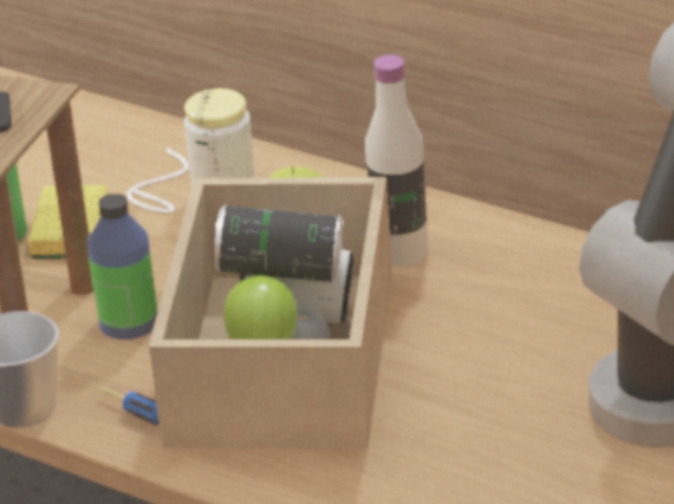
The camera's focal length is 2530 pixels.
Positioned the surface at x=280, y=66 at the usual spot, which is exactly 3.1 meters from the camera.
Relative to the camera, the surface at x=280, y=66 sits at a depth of 3.1 meters.
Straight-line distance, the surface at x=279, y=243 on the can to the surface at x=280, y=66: 0.7 meters.
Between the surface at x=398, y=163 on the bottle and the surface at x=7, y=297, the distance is 0.4 meters.
